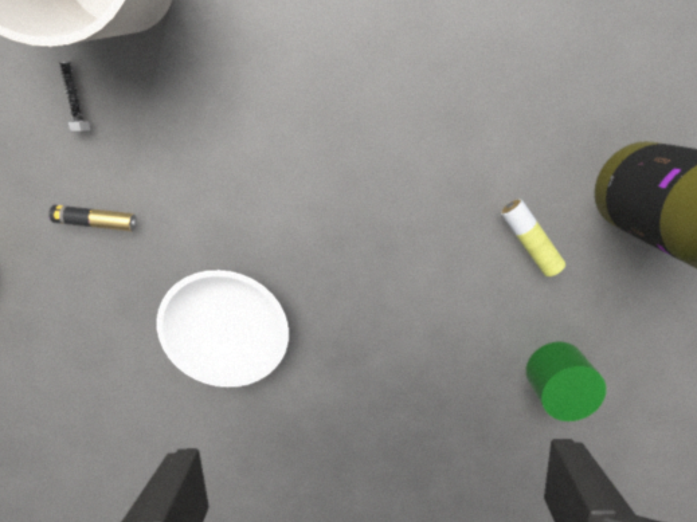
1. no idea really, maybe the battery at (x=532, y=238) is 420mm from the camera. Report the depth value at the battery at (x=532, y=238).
284mm
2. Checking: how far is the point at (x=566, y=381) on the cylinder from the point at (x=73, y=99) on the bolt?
320mm
